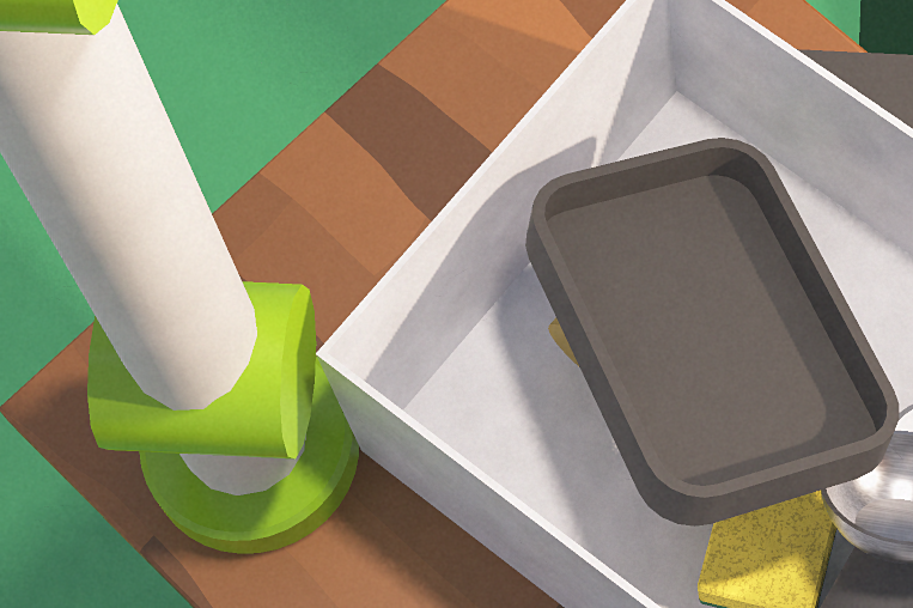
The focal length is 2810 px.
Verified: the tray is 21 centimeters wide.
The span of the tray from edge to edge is 21 centimeters.
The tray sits 214 centimeters from the camera.
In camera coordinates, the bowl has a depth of 213 centimeters.
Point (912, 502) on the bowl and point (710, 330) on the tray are 20 centimeters apart.
